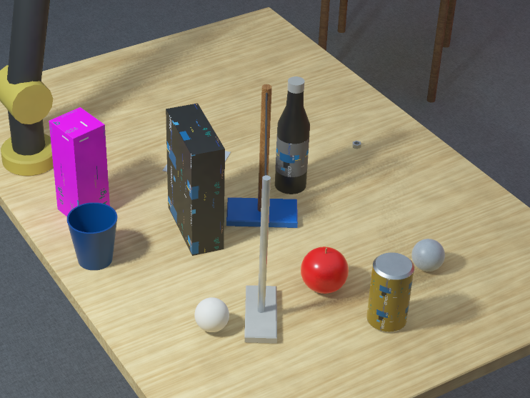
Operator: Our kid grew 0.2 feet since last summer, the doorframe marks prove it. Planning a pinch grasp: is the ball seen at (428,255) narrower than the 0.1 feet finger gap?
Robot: No.
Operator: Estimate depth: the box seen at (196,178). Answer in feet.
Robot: 6.6 feet.
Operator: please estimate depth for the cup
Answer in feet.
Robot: 6.6 feet.
